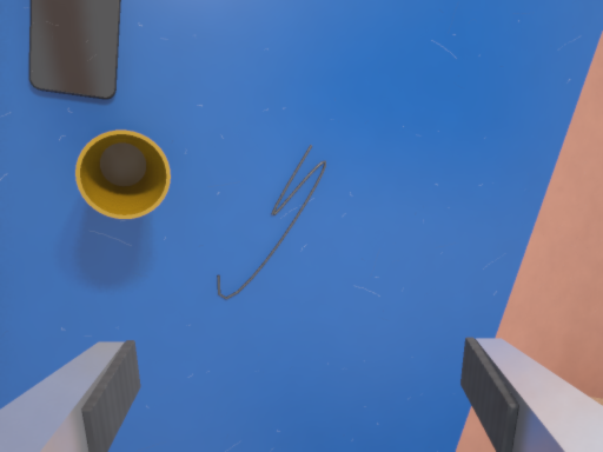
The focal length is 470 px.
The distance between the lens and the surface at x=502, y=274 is 64 cm.
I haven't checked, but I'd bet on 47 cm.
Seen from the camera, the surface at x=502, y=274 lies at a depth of 64 cm.
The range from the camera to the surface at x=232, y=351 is 52 cm.
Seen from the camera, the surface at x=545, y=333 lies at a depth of 202 cm.
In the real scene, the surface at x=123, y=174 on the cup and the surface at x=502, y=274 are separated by 50 cm, point to point.
